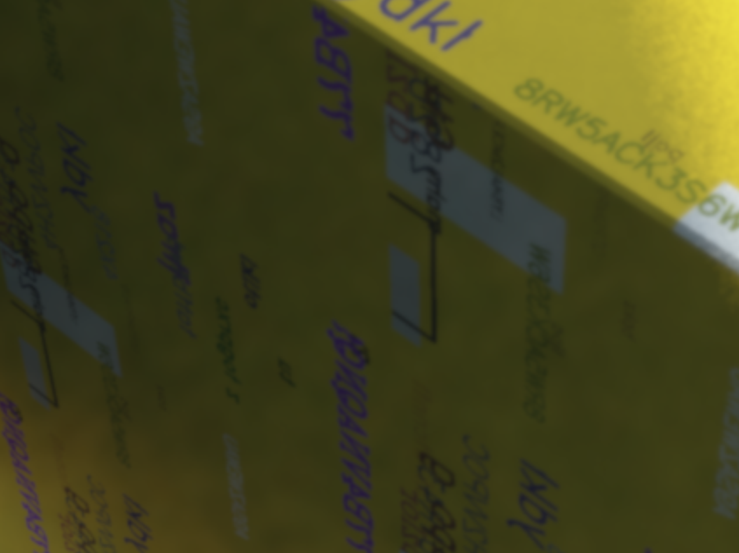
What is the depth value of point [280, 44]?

27.9 cm

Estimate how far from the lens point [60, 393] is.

39.2 cm

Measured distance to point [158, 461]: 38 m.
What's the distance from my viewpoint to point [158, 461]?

That 38 m doesn't fit this picture. I'd estimate 37.8 cm.

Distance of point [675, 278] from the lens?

24.8 cm

